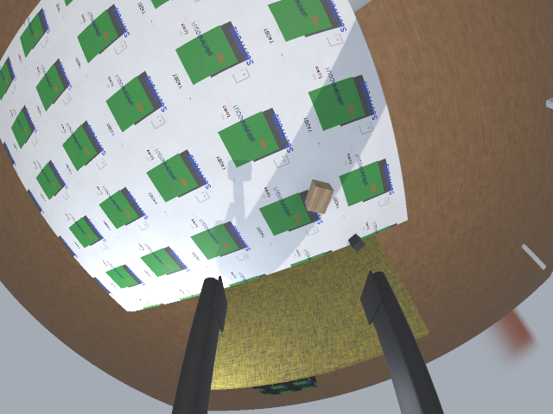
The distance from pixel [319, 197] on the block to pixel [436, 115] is 44in.
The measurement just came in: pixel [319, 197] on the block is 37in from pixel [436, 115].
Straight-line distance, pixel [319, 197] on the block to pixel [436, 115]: 37in.
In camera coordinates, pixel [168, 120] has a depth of 11.4in.
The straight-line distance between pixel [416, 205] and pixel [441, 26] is 35.7in.
